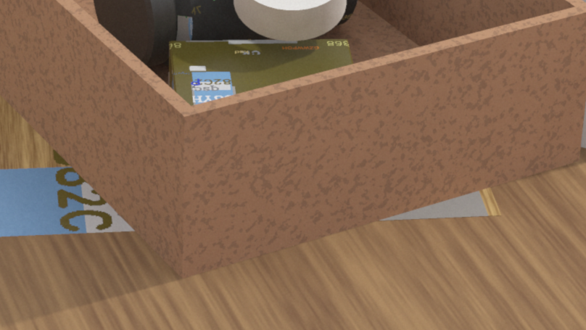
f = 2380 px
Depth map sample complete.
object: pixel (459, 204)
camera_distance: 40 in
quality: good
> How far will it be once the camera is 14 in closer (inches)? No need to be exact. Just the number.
26
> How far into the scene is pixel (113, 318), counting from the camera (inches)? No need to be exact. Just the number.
37
